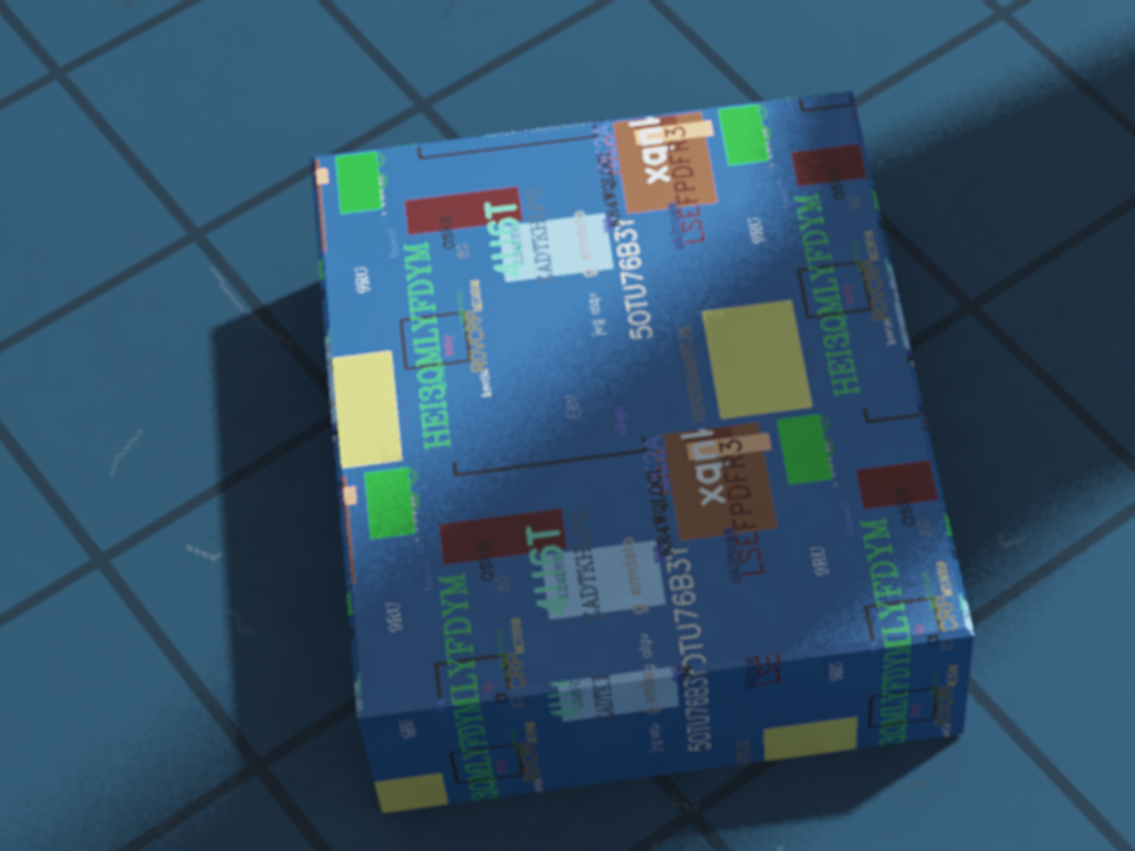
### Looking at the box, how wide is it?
7.4 cm.

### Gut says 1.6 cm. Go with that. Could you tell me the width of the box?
7.4 cm.

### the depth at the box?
35.6 cm.

